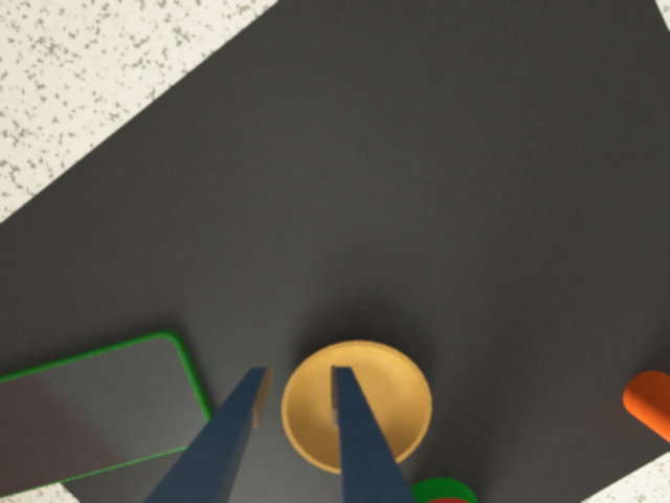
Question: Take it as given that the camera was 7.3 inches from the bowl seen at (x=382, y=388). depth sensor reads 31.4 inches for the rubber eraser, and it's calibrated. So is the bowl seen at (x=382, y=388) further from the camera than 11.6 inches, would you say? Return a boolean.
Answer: false

